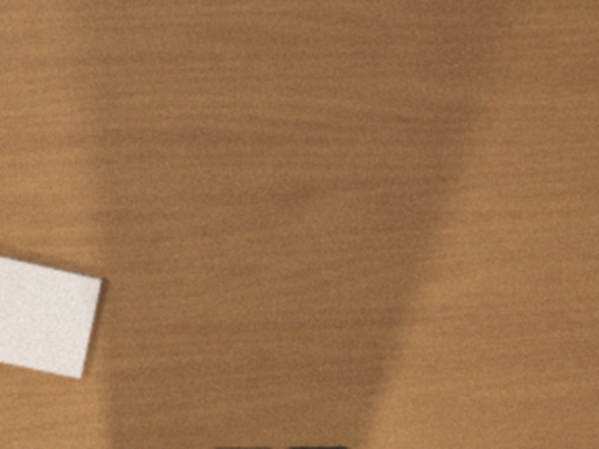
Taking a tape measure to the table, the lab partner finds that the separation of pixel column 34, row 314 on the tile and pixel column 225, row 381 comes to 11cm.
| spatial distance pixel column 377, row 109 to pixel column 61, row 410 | 24cm |
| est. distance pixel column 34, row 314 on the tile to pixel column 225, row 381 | 11cm |
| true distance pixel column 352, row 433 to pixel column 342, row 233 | 12.3cm |
